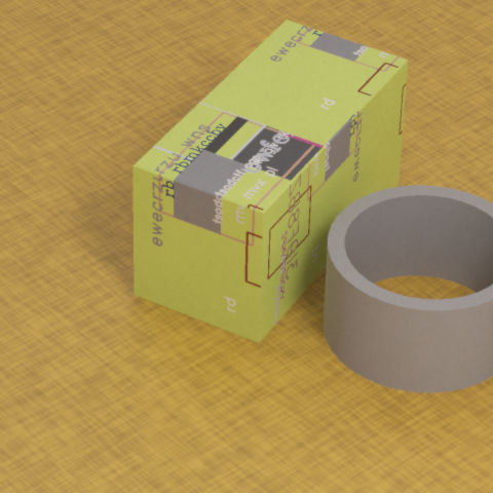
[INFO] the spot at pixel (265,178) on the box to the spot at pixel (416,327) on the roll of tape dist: 9.5 centimeters
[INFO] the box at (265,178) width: 8.6 centimeters
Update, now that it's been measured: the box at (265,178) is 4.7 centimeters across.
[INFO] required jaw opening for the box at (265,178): 4.7 centimeters
